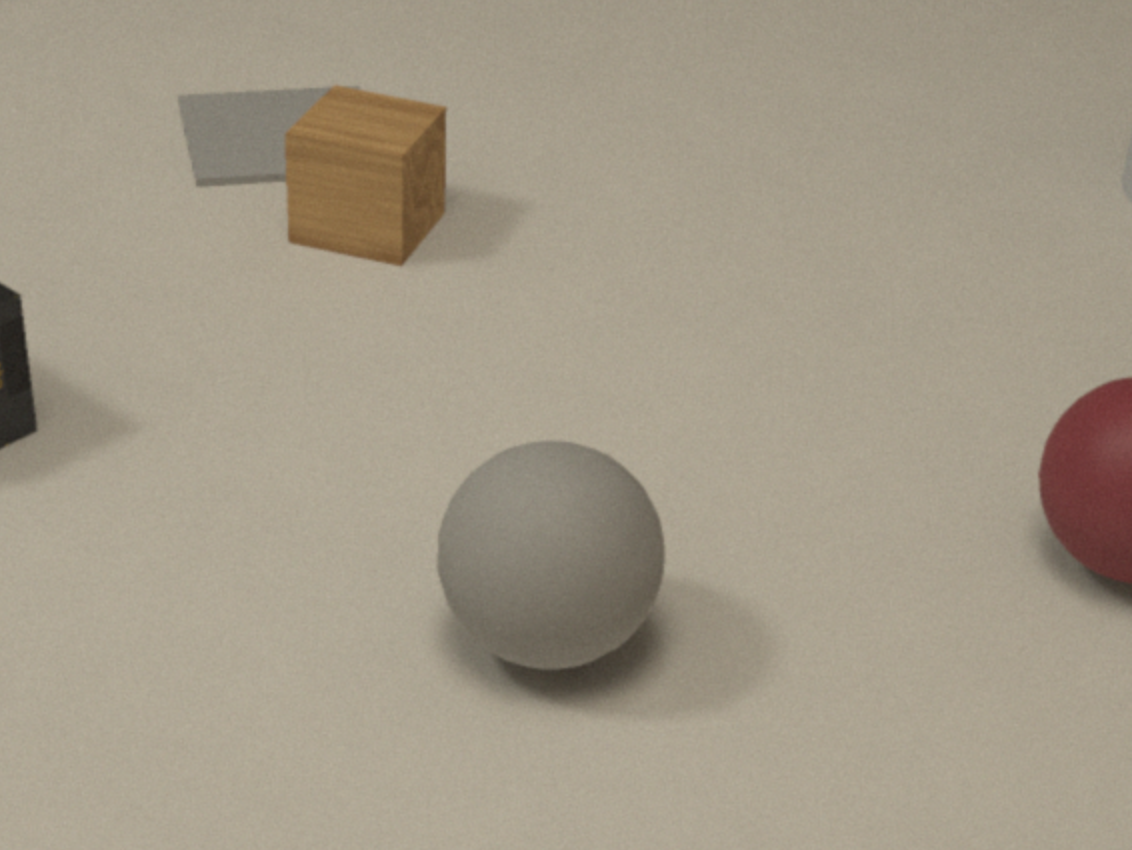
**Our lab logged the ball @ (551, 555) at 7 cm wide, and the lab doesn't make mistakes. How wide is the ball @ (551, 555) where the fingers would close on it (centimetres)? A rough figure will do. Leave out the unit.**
7

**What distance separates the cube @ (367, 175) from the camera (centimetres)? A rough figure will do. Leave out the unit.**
85

